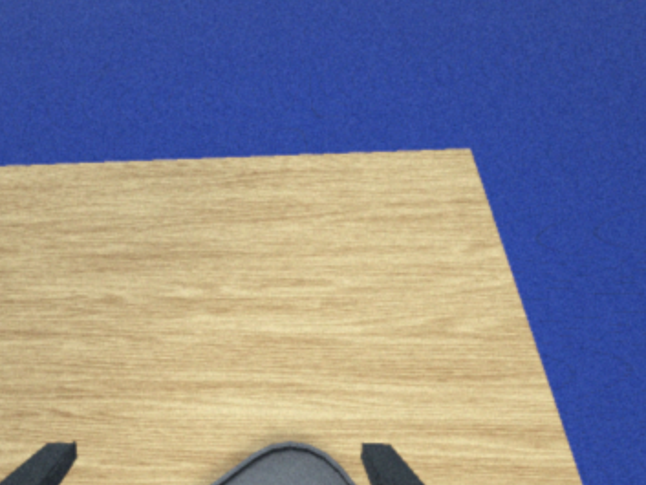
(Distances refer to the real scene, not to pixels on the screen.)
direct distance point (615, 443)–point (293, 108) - 178 cm
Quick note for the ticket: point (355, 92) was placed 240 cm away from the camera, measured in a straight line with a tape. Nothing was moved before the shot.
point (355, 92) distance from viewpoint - 240 cm
